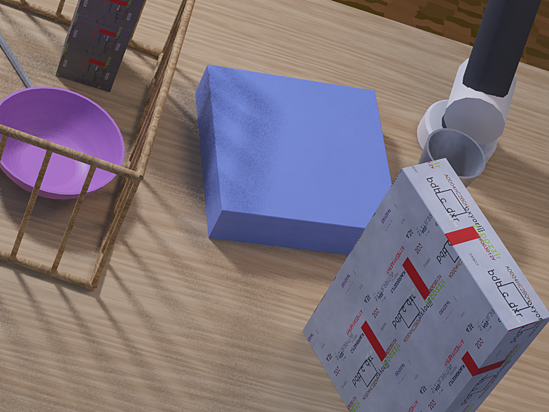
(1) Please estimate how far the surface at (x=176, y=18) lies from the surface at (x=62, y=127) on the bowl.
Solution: 21 cm
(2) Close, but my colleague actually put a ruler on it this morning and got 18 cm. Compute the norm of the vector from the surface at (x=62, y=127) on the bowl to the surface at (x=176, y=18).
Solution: 18 cm
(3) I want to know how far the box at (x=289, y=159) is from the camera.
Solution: 166 cm
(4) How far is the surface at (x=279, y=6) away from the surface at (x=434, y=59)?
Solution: 20 cm
